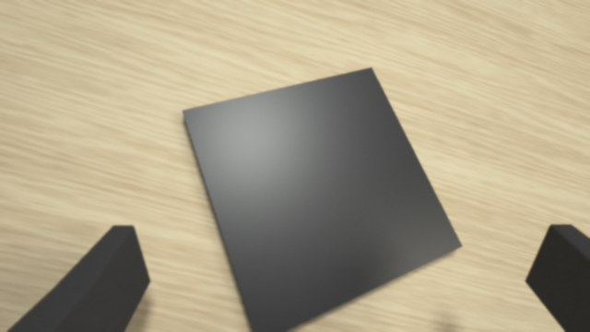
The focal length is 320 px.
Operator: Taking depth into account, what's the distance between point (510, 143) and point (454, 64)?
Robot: 4.6 cm
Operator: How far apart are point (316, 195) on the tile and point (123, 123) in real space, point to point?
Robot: 7.4 cm
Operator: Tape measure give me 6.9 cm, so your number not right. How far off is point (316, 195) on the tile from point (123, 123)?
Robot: 6.9 cm
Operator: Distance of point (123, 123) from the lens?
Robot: 10.8 cm
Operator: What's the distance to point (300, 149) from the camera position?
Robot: 11.4 cm
